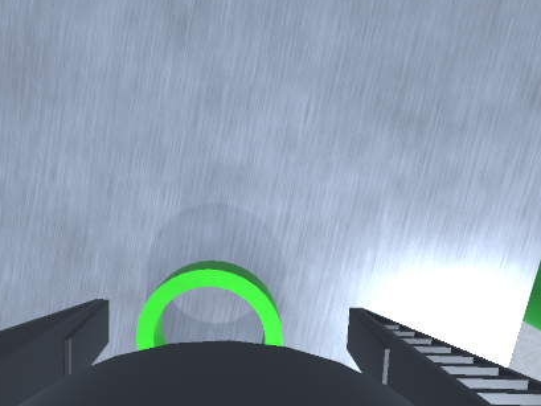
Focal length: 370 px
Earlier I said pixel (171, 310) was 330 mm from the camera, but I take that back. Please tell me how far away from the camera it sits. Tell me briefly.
It's 269 mm away.
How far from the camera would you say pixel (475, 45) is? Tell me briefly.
263 mm.
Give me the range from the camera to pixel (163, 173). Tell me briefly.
It's roughly 260 mm from the lens.
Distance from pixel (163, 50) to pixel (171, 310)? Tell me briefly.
Estimated: 183 mm.
